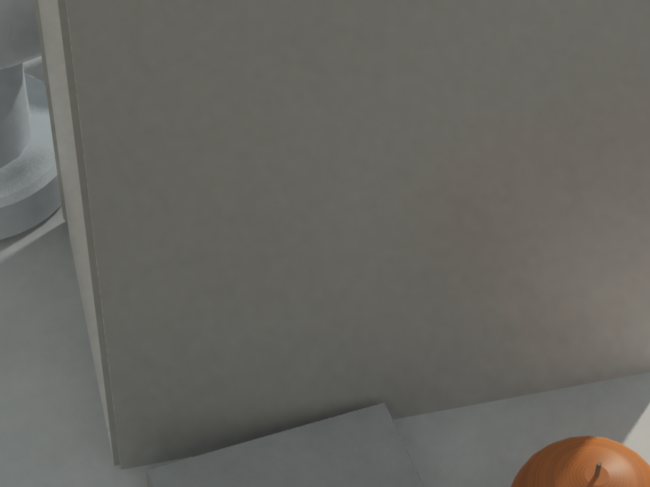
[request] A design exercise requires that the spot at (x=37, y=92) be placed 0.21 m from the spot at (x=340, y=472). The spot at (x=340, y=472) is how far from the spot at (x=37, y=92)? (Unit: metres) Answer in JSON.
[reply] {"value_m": 0.33}
